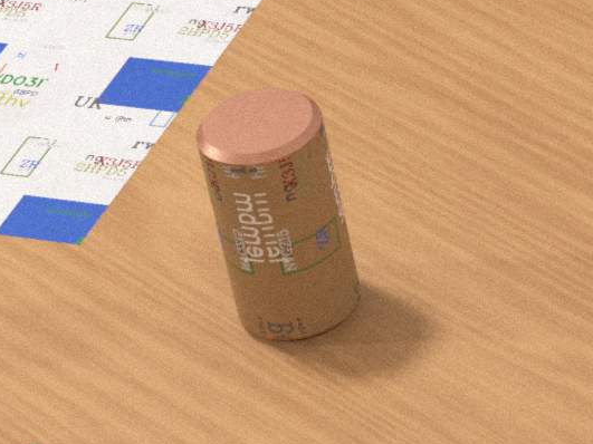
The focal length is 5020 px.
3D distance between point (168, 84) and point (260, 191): 0.3 m
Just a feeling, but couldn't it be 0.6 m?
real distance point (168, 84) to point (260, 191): 0.3 m
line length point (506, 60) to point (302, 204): 0.3 m
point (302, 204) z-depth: 2.6 m
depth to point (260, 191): 2.6 m
